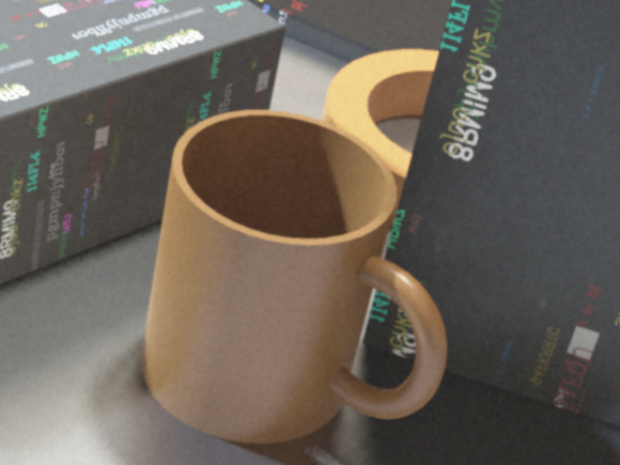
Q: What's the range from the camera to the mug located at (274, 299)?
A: It's 53.4 centimetres away.
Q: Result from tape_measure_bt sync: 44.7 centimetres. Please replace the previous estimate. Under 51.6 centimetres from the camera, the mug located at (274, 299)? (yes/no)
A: Yes.
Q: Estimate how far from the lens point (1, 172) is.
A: 48.6 centimetres from the camera.
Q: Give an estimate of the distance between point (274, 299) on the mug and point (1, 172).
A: Straight line: 9.6 centimetres.
